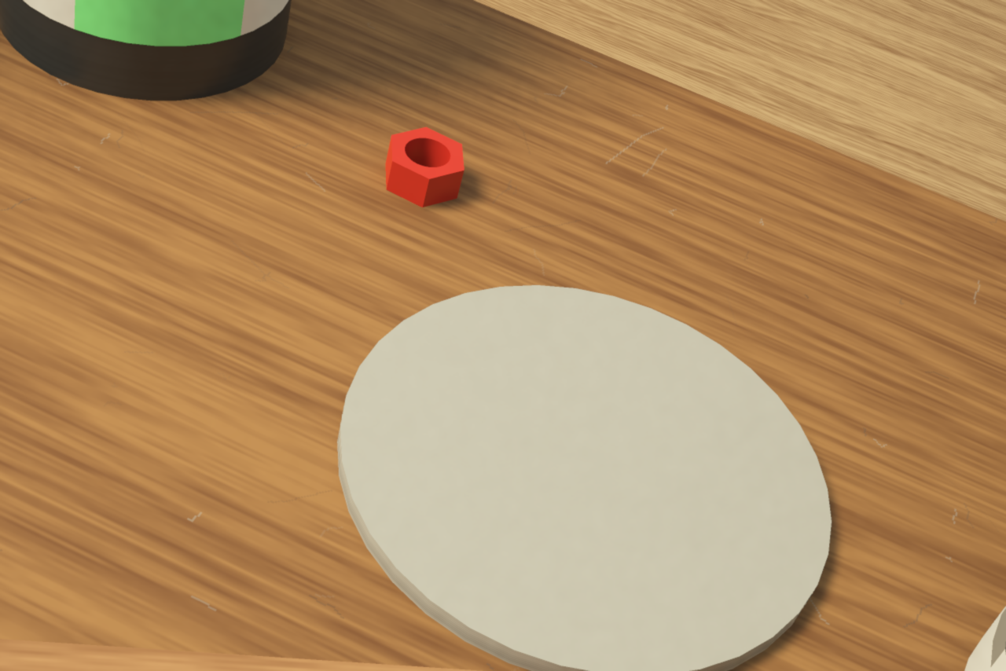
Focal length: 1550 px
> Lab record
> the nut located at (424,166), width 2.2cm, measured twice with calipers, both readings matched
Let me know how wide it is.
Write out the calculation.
Actual size = 2.2 cm, as given
No estimate is needed, so the answer is 2.2 cm.
